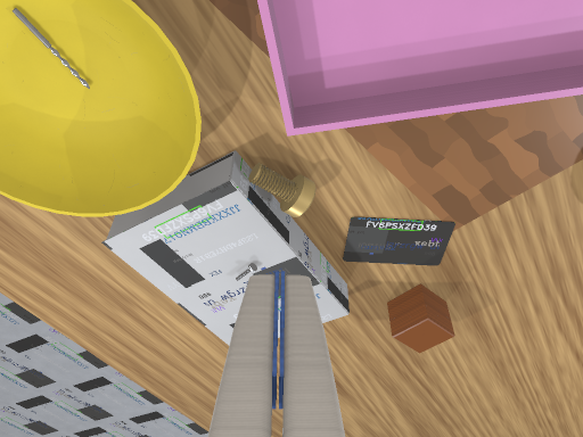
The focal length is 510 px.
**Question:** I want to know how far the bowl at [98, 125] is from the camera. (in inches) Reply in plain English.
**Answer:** Roughly 13.9 in.

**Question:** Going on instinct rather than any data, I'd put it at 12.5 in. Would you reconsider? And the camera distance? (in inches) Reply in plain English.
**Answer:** Close to 13.9 in.

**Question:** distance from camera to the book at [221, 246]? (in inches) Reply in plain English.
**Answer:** The book at [221, 246] sits about 15.4 in away.

